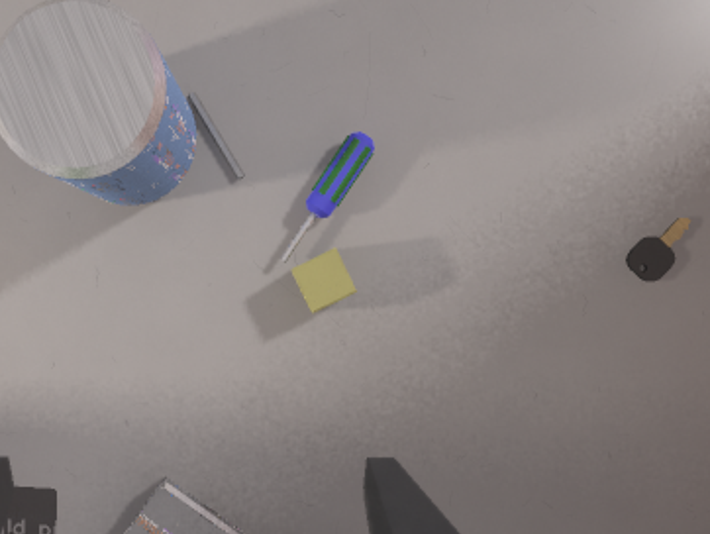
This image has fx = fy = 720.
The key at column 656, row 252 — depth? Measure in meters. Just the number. 0.419
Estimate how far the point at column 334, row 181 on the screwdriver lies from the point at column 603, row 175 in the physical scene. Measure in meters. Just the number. 0.148
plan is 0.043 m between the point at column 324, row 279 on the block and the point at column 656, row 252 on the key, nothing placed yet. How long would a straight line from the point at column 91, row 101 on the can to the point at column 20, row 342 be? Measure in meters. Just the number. 0.169
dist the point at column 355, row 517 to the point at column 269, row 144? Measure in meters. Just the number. 0.215
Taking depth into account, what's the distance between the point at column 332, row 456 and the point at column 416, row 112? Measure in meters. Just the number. 0.196
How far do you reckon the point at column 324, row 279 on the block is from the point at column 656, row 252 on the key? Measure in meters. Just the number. 0.182
